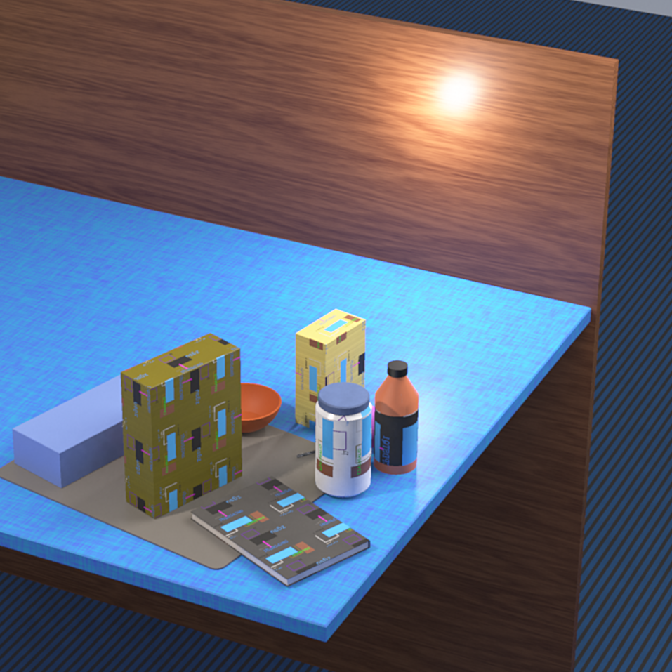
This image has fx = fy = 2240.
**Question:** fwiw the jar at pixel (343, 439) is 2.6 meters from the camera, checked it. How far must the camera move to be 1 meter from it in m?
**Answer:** 1.6 meters

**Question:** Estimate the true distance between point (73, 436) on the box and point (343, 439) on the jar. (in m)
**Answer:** 0.33 meters

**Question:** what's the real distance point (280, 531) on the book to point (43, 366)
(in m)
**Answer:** 0.51 meters

